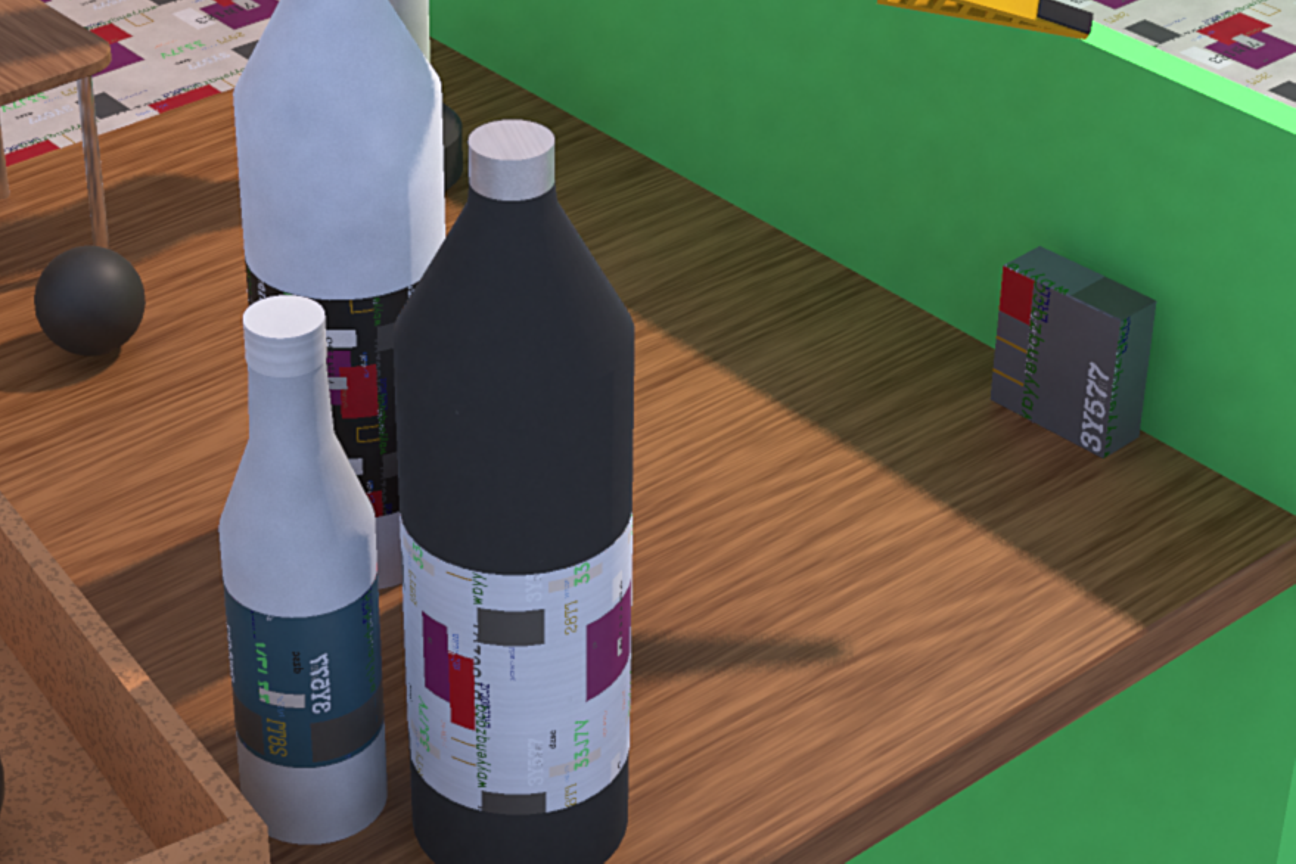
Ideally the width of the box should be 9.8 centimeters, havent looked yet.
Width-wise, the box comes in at 7.7 centimeters.
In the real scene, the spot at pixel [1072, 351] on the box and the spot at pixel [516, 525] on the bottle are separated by 43 centimeters, point to point.
